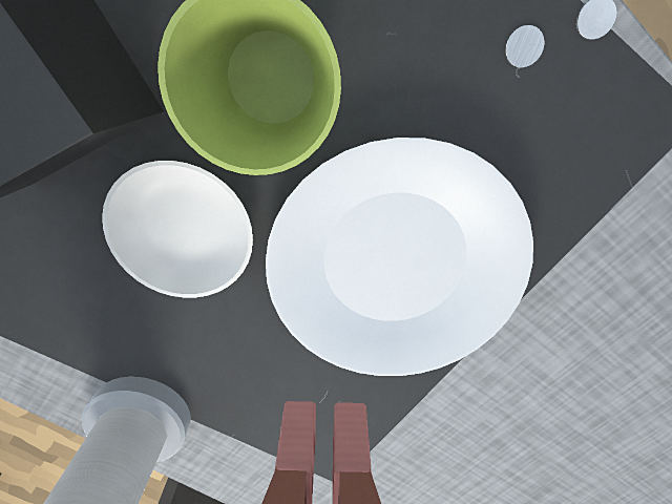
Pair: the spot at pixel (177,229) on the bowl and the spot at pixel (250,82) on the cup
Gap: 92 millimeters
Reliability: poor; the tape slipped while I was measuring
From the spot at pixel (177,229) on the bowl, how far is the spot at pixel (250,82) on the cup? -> 117 millimeters
